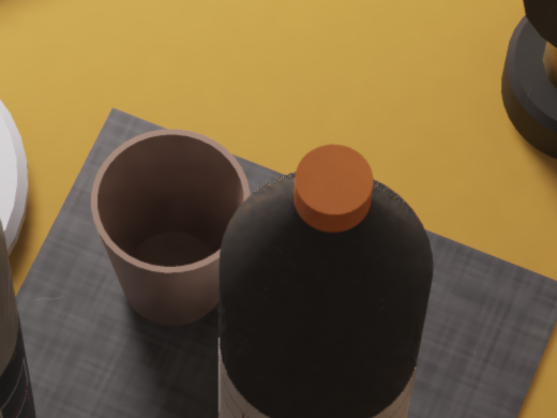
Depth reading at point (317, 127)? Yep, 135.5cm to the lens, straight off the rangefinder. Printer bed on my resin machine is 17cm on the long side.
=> 135.5cm
